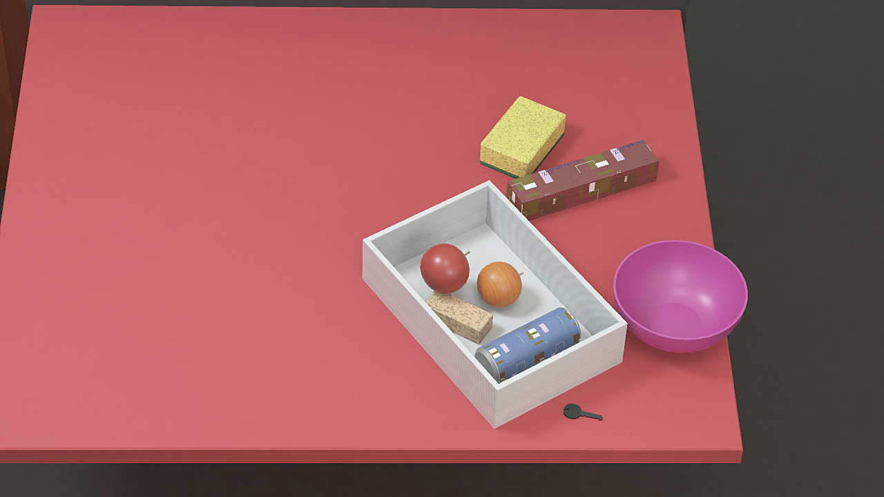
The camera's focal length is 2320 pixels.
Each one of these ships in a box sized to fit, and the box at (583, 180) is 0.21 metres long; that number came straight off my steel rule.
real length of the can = 0.13 metres
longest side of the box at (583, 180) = 0.21 metres
